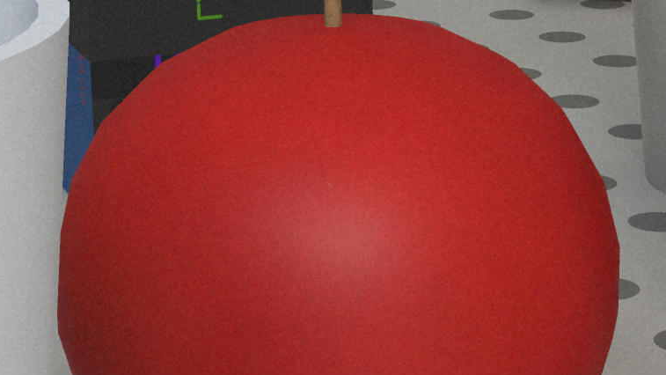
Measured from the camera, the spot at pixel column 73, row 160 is 48.8 cm away.
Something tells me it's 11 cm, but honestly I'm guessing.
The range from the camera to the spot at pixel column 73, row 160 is 48.8 cm.
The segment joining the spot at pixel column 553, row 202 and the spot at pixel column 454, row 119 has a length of 1.8 cm.
